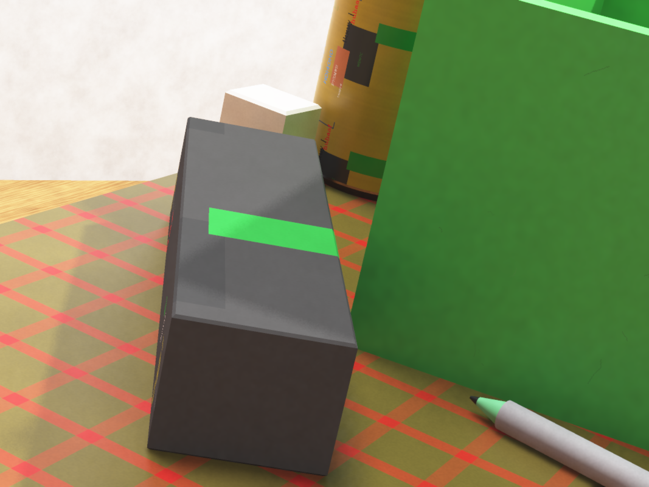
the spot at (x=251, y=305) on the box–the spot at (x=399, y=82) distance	23.1 centimeters.
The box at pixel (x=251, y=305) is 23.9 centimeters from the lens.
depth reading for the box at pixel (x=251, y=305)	23.9 centimeters.
